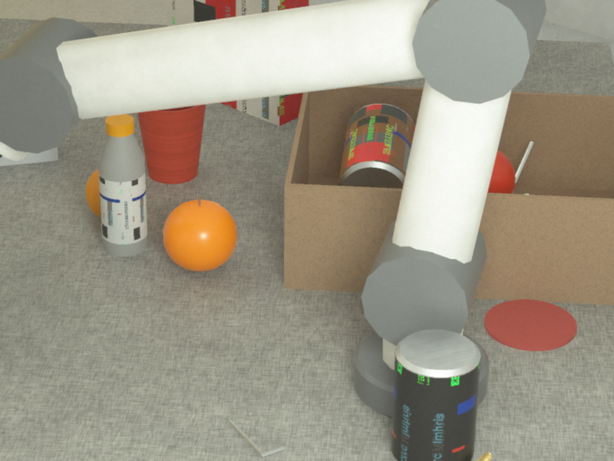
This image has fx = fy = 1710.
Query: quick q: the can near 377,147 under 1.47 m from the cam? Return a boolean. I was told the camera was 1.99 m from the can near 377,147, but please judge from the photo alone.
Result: False.
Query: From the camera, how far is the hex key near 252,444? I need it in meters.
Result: Roughly 1.53 m.
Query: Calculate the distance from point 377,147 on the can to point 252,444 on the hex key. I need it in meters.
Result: Roughly 0.37 m.
